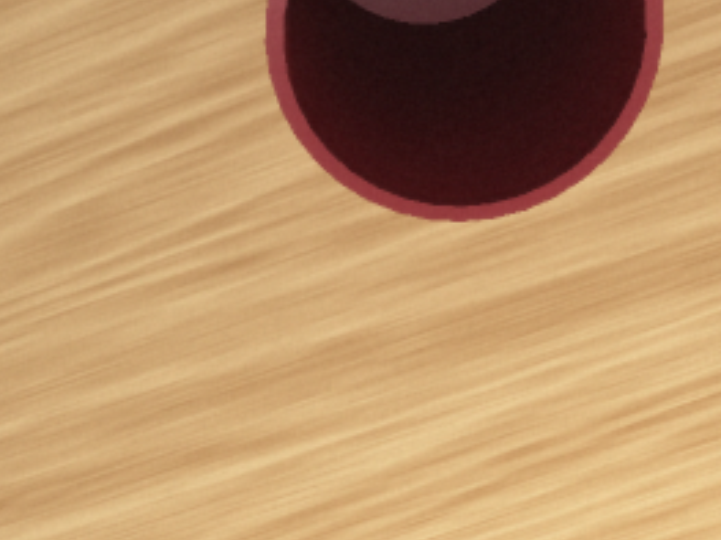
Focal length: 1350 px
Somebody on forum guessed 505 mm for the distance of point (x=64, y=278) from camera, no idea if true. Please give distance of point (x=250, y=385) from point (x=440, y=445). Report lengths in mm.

approx. 60mm

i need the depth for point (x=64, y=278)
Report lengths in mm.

approx. 375mm

